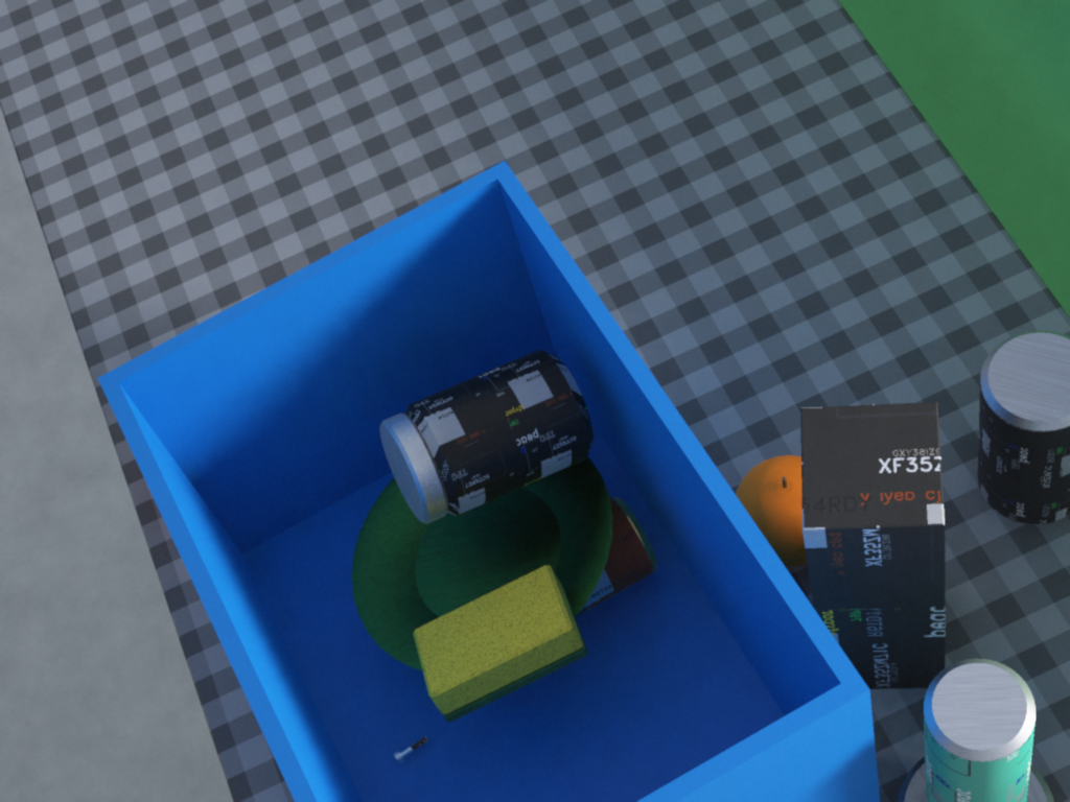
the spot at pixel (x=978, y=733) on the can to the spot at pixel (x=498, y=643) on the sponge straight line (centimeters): 26.8
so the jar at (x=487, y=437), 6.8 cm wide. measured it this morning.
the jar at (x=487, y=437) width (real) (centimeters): 6.8
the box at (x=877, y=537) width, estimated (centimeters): 6.8
